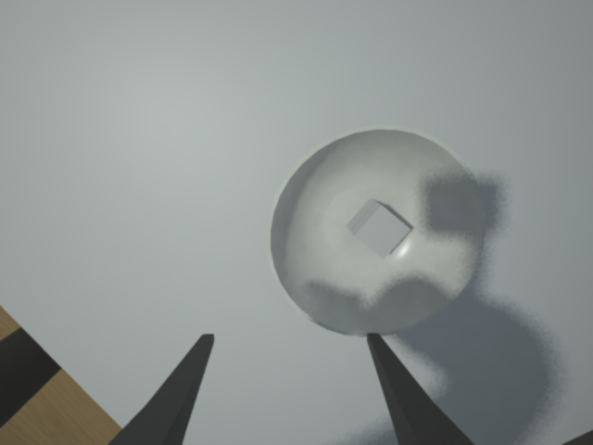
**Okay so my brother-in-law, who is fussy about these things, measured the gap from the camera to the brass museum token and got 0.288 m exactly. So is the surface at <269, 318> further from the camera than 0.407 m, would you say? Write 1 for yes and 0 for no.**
0

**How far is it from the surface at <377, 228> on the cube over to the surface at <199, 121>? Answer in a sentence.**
The Euclidean distance from the surface at <377, 228> on the cube to the surface at <199, 121> measures 0.167 m.

